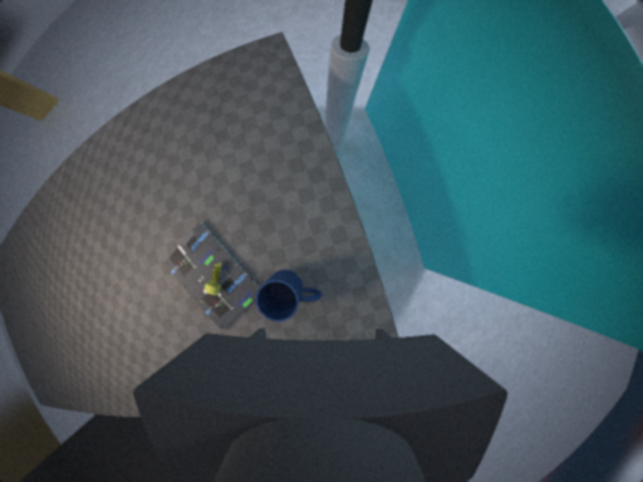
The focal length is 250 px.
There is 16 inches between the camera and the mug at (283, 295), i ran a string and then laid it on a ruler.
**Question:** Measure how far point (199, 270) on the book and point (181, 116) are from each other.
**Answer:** Measured point to point, point (199, 270) on the book and point (181, 116) are 11.9 inches apart.

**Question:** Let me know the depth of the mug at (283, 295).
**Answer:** Seen from the camera, the mug at (283, 295) lies at a depth of 16 inches.

